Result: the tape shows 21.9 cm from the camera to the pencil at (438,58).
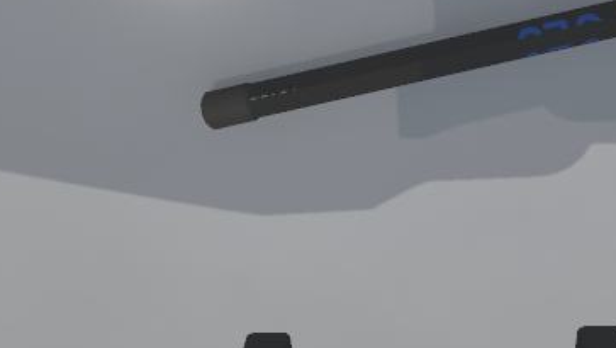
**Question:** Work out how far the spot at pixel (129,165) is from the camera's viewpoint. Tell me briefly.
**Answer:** The camera is 27.6 cm from the spot at pixel (129,165).

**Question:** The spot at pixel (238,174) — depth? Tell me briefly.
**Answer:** That's 27.3 cm.

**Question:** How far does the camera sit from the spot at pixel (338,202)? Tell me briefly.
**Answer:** The camera is 27.6 cm from the spot at pixel (338,202).

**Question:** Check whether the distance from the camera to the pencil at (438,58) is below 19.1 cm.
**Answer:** No.

